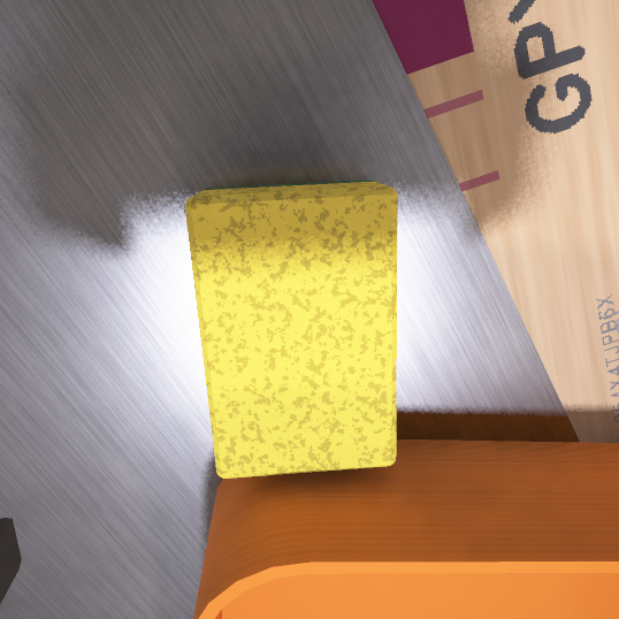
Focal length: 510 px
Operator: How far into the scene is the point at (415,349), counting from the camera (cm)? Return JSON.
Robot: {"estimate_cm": 18.8}
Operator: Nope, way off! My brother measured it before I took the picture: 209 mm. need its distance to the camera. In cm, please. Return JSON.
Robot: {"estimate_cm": 20.9}
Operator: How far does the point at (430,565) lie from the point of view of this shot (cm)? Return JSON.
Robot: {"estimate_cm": 15.6}
